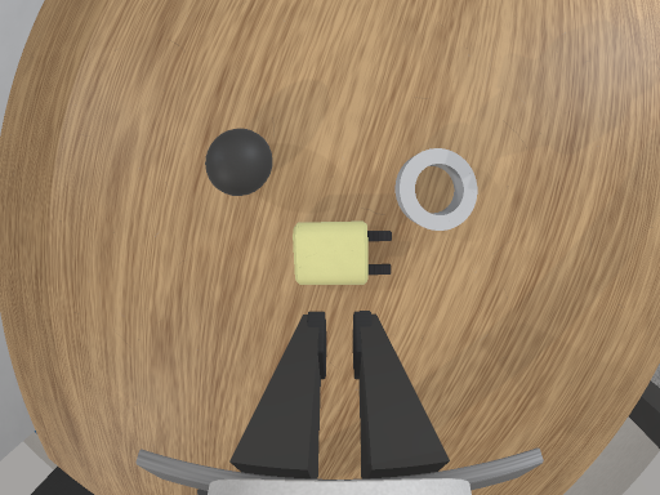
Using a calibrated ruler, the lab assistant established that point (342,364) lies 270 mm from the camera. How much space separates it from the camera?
270 mm.
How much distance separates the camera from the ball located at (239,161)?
~192 mm.
